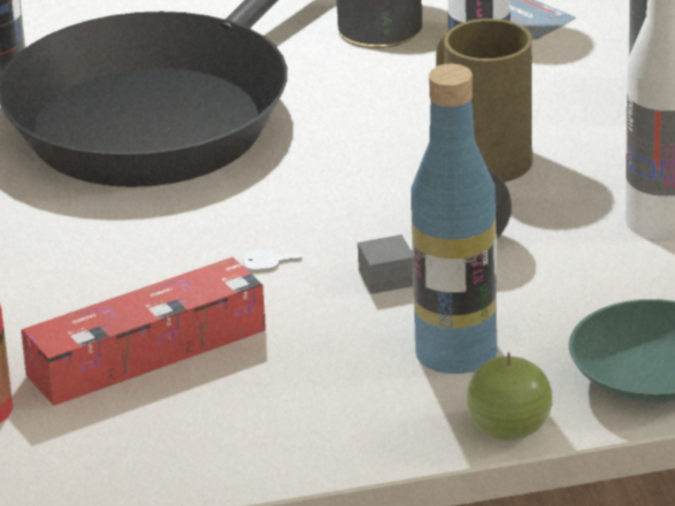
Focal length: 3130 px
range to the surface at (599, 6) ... 9ft
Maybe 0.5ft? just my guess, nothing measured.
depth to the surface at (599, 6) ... 9ft
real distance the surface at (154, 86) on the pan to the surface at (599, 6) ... 1.3ft
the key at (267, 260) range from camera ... 7.9ft
